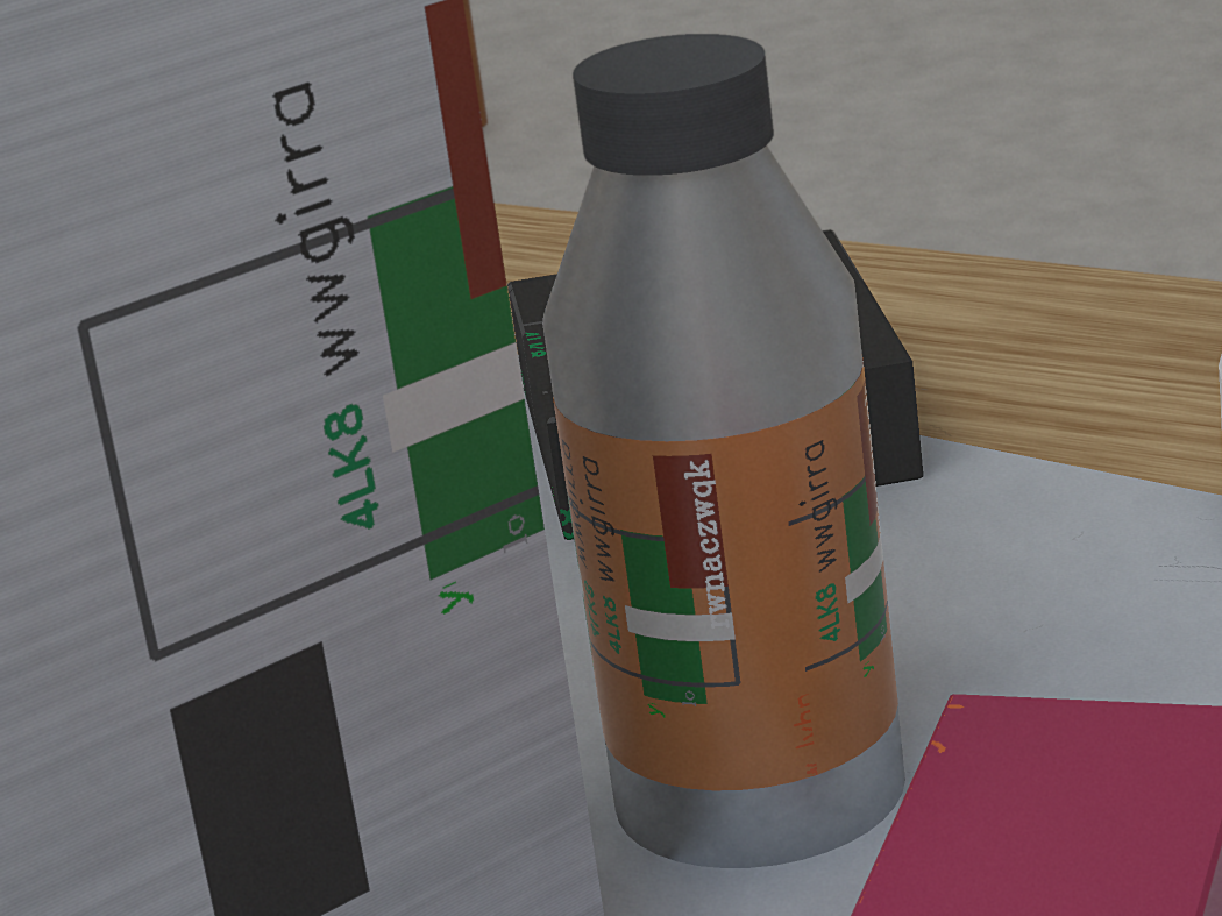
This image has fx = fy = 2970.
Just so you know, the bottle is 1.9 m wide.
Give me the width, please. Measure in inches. 1.9 m can't be right. It looks like about 1.9 in.
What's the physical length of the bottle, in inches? Looks like 5.4 in.
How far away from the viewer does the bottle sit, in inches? Roughly 18.1 in.
